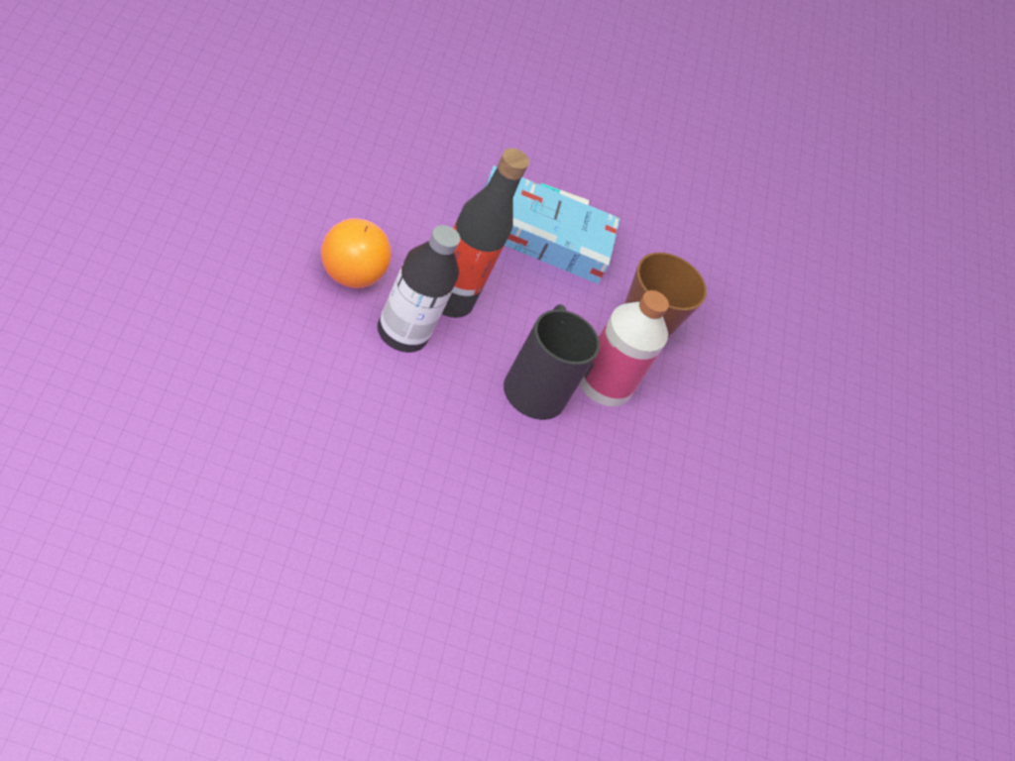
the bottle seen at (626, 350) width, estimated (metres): 0.07
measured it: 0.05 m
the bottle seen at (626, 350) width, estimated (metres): 0.05
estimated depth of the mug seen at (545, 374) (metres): 1.3
